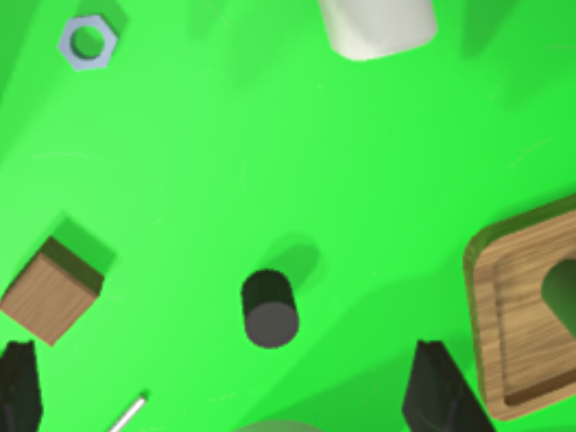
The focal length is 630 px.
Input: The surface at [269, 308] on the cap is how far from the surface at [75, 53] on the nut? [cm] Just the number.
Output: 10.1
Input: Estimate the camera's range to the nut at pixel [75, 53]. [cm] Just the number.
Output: 17.8
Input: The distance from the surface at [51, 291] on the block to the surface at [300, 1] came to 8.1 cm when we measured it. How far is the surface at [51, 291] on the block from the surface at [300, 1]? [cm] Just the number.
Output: 8.1
